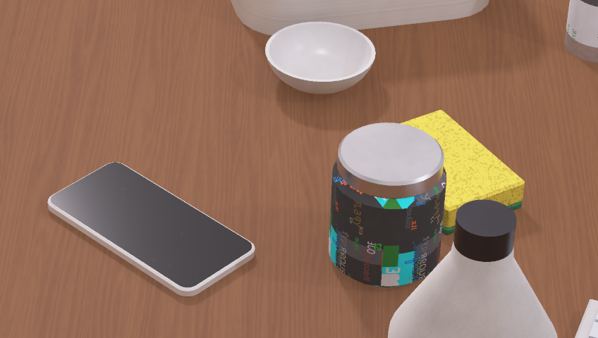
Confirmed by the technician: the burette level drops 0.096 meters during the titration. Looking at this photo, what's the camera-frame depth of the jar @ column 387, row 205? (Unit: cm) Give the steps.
Actual span ≈ 8.0 cm
Edges: (331, 201), (444, 208)
Apparent span = √((444 - 331)² + (208 - 201)²) = 113 px
Focal length ≈ 1940 px
Depth = focal length × actual span / apparent span = 1940 × 8.0 / 113 = 137.3 cm
